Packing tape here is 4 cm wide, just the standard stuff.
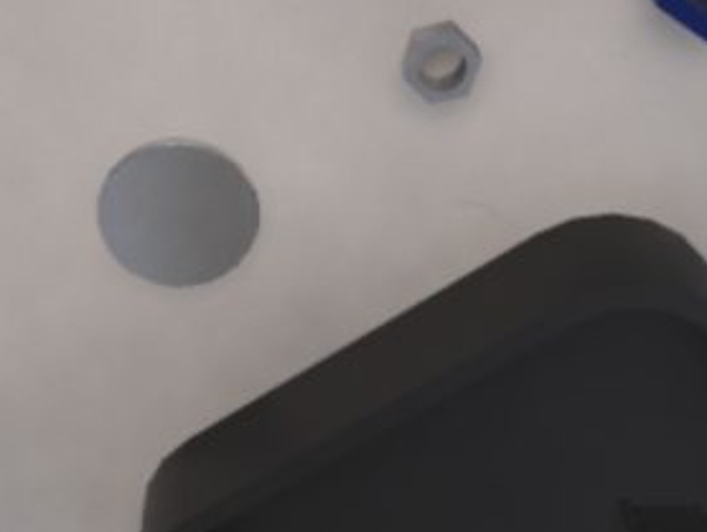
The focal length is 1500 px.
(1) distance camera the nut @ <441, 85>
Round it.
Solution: About 21 cm.
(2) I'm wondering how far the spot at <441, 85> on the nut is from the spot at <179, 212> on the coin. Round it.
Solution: About 4 cm.
